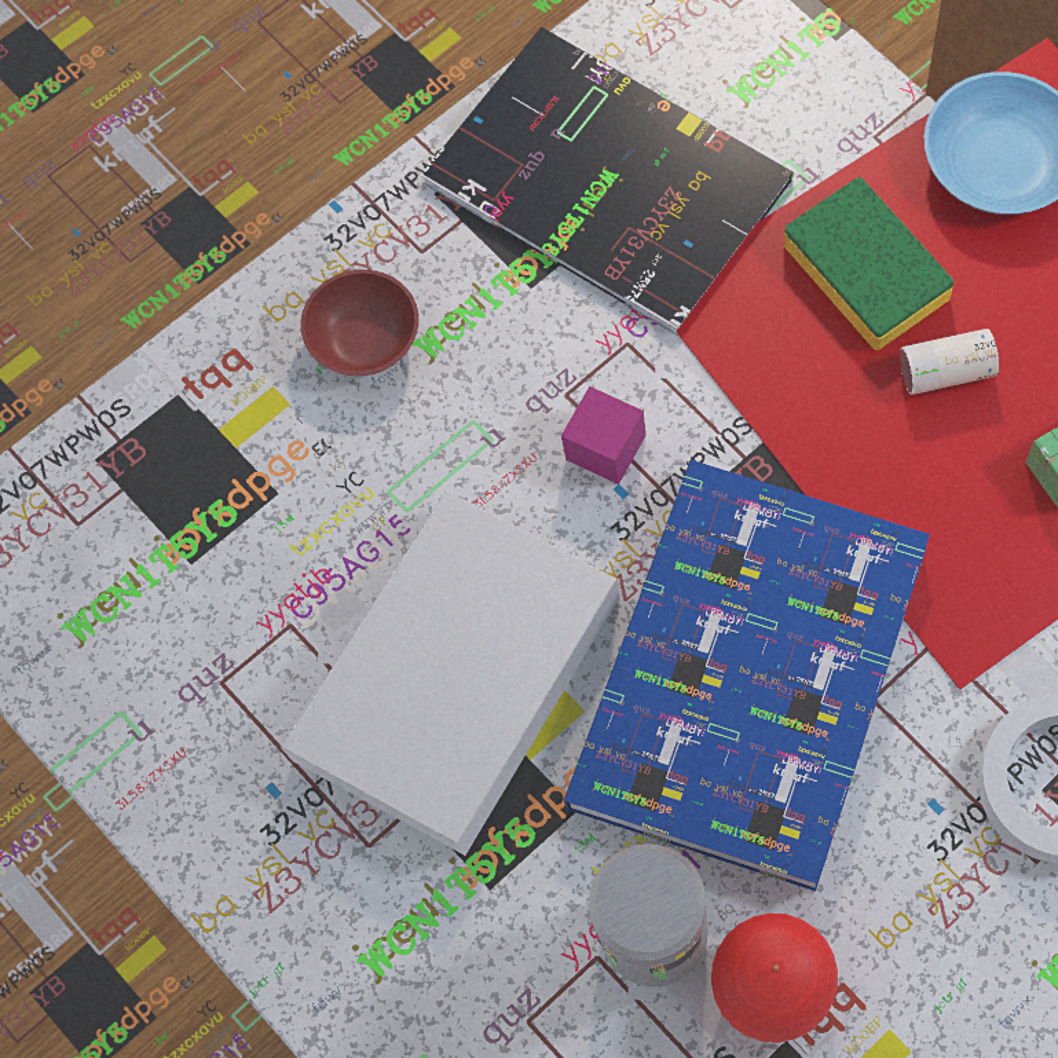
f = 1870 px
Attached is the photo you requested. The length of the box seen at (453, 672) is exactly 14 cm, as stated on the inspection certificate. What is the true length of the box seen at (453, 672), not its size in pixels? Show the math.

Real size ≈ 14.0 cm (your figure)
Answer: 14.0 cm
